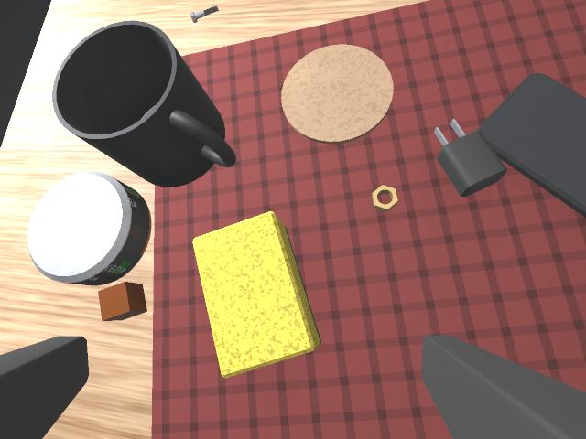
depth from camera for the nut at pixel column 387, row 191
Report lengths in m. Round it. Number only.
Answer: 0.25
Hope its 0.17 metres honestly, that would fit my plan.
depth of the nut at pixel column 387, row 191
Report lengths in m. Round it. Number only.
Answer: 0.25
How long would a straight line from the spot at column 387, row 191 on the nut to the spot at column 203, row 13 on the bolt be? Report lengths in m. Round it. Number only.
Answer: 0.24
